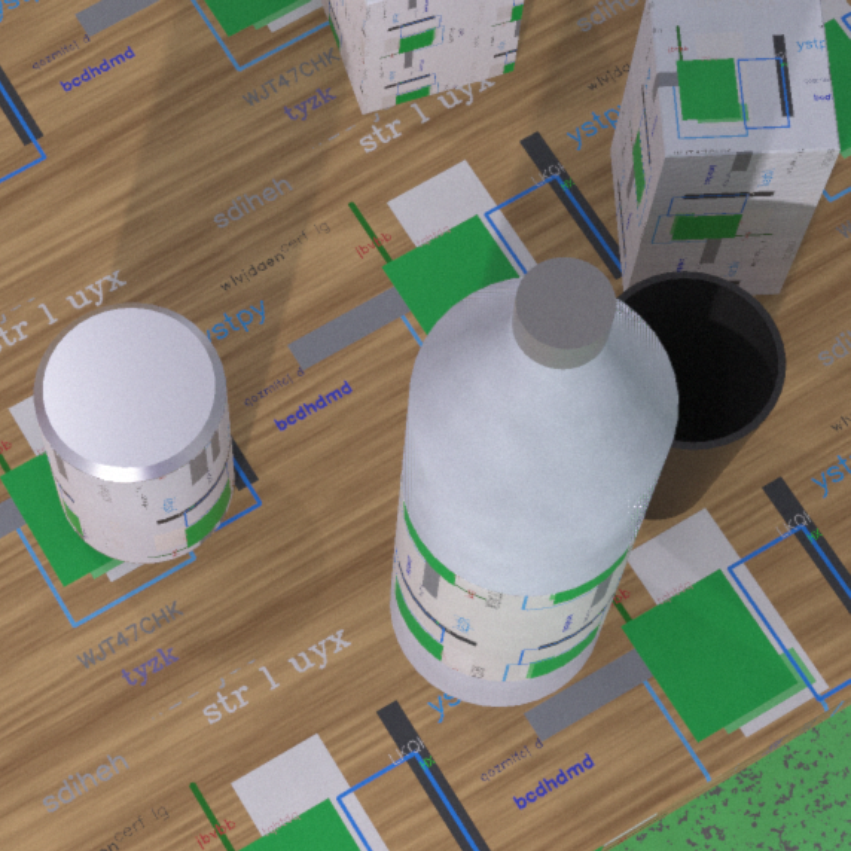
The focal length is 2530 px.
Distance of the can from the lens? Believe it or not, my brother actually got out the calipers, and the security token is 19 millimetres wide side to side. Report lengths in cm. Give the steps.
Physical size ≈ 7.2 cm
Edges: (43, 442), (230, 425)
Size in pixels = √((230 - 43)² + (442 - 425)²) = 188 px
Depth = focal length · physical size / size in pixels = 2530 · 7.2 / 188 = 96.9 cm
